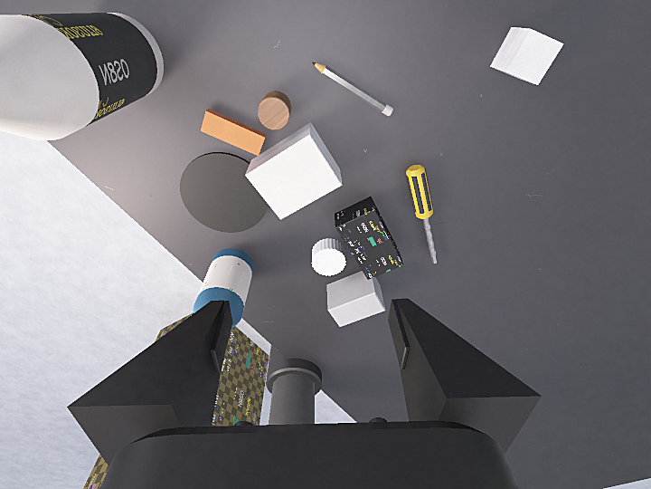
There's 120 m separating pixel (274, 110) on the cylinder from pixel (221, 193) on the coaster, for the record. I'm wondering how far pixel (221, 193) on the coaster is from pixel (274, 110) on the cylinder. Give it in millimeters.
120 m can't be right. It looks like about 115 millimeters.
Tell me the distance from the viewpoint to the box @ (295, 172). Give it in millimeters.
Approximately 320 millimeters
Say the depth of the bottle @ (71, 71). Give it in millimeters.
Approximately 191 millimeters
